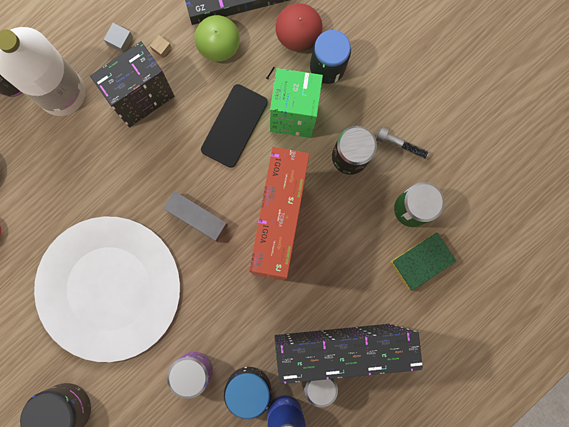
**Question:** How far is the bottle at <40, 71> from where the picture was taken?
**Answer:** 48.8 inches, roughly.

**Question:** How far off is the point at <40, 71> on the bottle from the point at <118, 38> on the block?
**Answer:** I'd say 9.8 inches.

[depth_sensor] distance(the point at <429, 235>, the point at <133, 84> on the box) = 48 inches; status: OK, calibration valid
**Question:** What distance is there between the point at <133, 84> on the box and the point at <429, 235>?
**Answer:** You said it's 48 inches.

